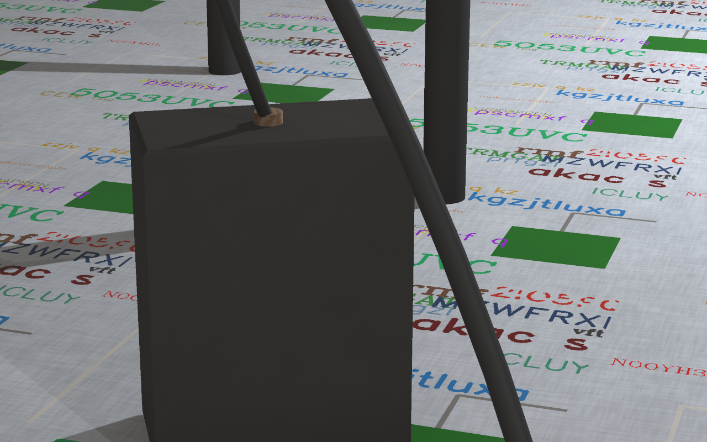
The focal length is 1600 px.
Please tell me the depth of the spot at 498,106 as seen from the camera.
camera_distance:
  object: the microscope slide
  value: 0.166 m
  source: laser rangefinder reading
1.263 m.

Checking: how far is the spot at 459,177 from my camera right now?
1.034 m.

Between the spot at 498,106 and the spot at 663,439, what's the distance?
0.572 m.

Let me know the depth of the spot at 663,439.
0.723 m.

